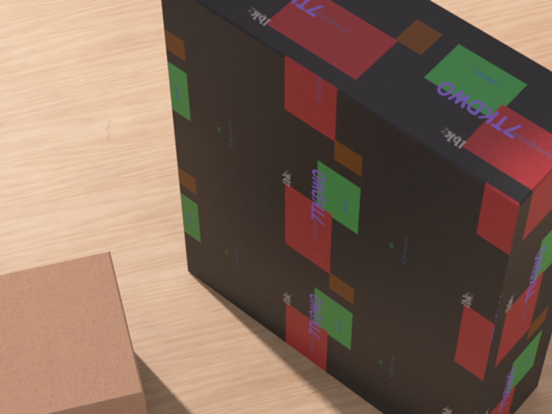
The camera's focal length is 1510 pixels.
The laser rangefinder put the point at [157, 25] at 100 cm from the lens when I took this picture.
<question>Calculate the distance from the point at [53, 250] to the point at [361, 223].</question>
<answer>It comes to 25.4 cm.</answer>
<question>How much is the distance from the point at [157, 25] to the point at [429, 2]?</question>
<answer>35.6 cm</answer>
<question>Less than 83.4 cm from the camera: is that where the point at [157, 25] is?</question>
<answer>no</answer>
